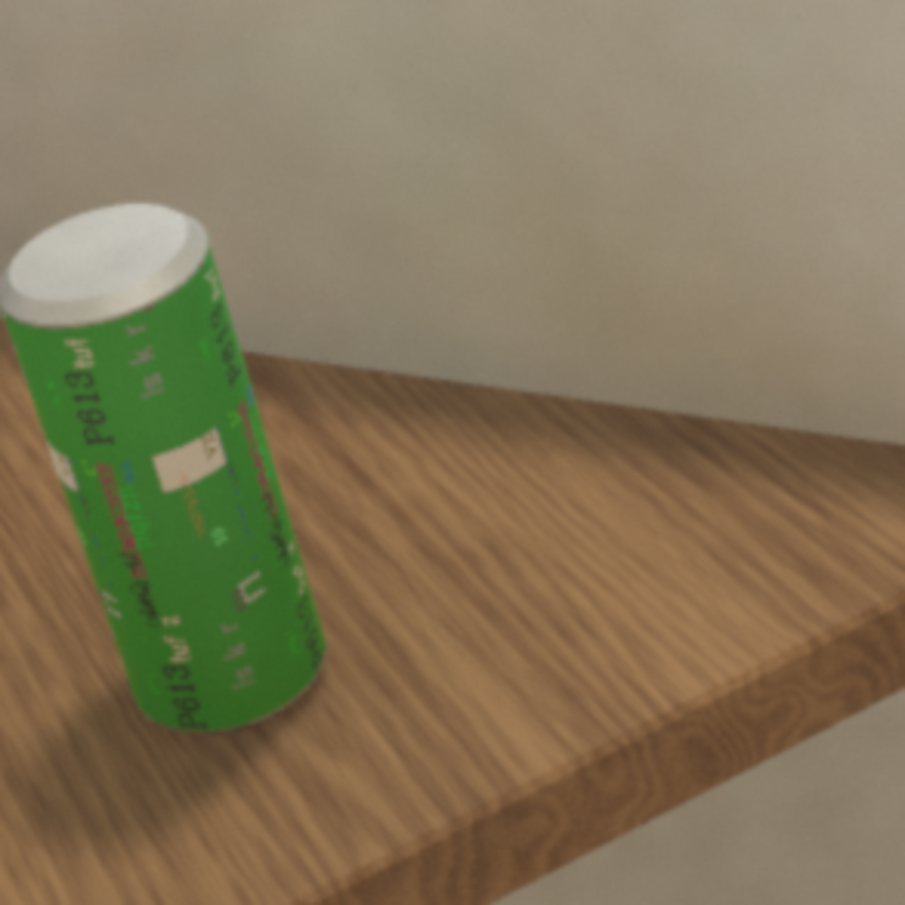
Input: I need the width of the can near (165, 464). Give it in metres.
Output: 0.051
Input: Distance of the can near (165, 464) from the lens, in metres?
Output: 0.59
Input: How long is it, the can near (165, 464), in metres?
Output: 0.139
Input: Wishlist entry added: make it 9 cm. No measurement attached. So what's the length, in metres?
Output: 0.139
